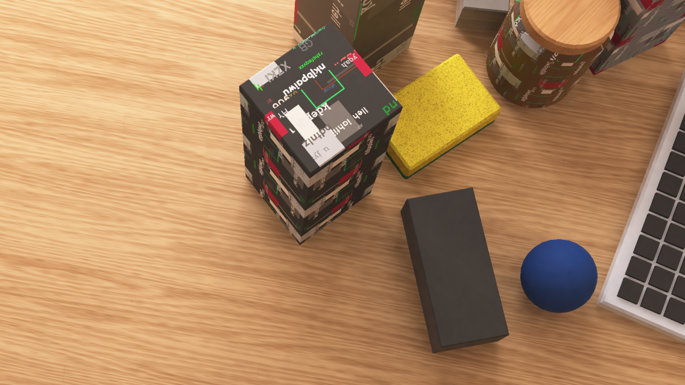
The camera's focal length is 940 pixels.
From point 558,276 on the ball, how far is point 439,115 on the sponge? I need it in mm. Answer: 160 millimetres.
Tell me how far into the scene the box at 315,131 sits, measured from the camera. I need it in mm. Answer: 582 millimetres.
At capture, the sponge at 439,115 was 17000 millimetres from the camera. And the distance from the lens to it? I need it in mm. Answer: 17000 millimetres can't be right. It looks like about 758 millimetres.
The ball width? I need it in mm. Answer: 55 millimetres.
